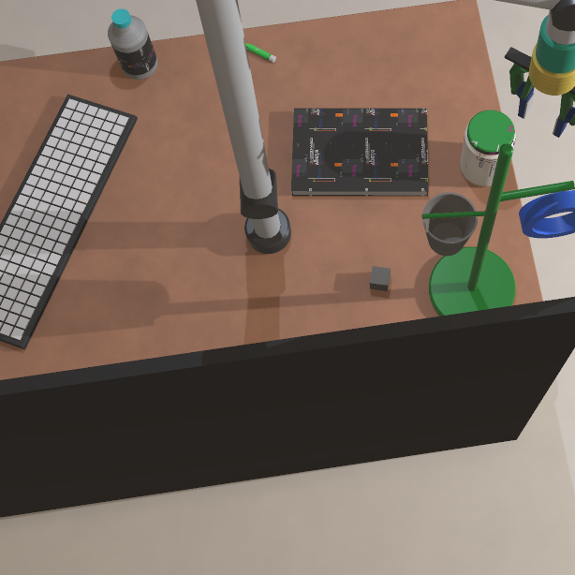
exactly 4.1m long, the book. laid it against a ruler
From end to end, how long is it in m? It looks closer to 0.2m, so I'd double-check that 4.1m.
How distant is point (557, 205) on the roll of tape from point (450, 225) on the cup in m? roughly 0.2m
